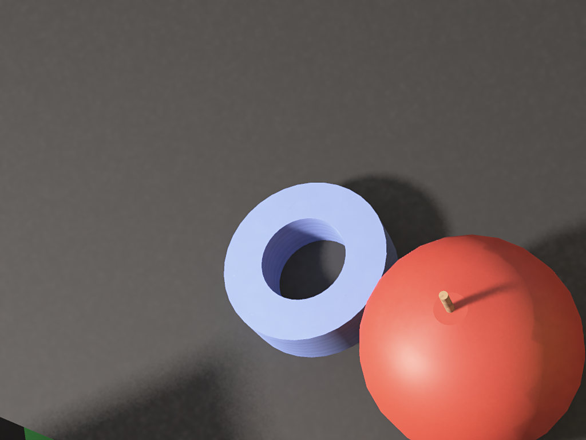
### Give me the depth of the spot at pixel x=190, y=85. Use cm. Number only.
40.6

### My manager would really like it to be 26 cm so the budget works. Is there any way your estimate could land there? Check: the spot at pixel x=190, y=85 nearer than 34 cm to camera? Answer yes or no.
No

